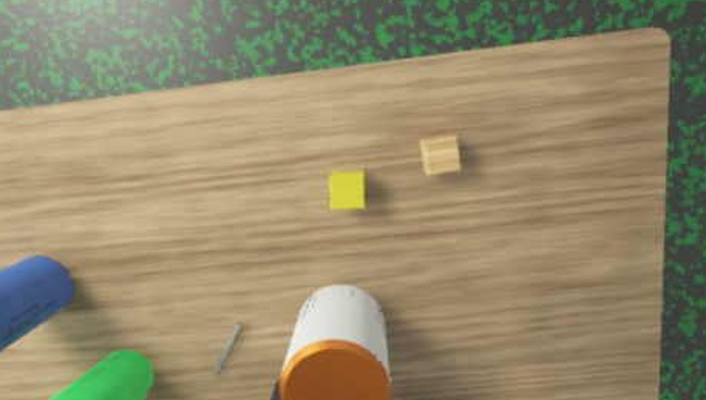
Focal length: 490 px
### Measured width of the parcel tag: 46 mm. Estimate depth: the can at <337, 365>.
311 mm.

